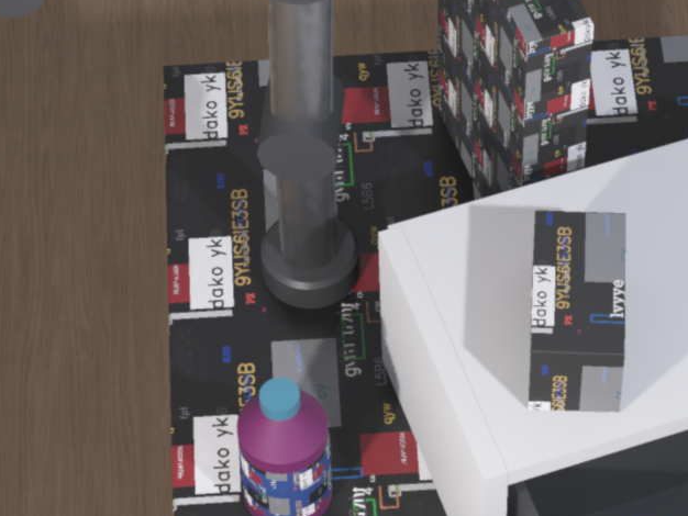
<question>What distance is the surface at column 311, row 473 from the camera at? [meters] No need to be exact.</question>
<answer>2.1</answer>
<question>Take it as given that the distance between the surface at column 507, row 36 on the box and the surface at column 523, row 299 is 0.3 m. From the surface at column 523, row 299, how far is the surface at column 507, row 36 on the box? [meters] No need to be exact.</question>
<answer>0.3</answer>
